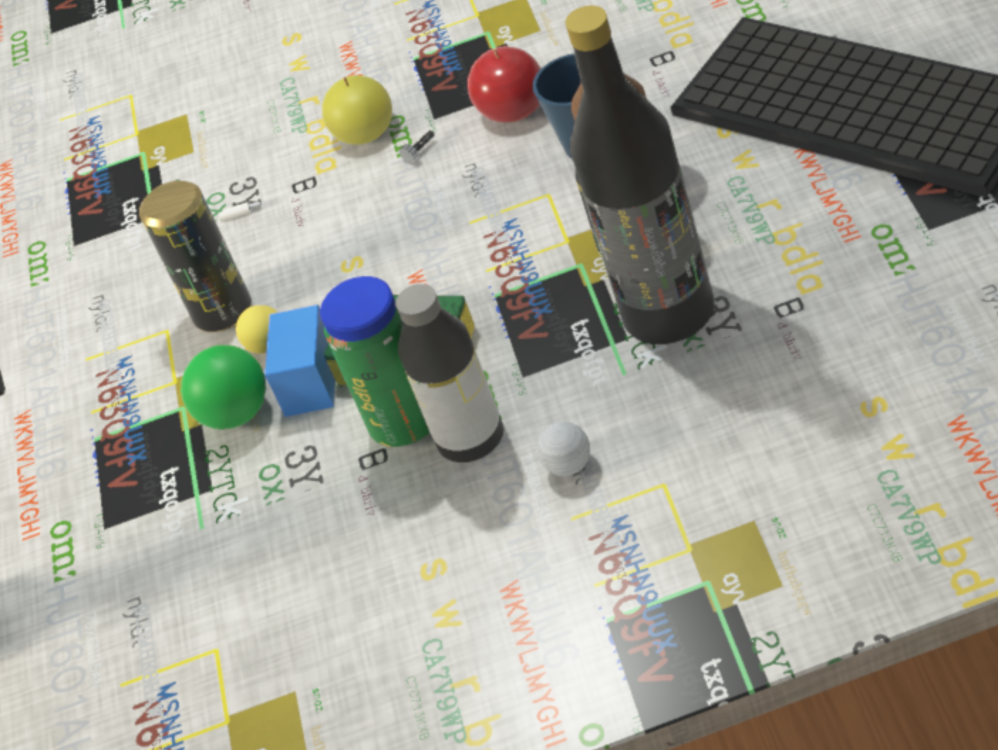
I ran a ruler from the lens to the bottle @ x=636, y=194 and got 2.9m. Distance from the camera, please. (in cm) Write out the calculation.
Depth = 290.0 cm (your figure)
No estimate is needed, so the answer is 290.0 cm.
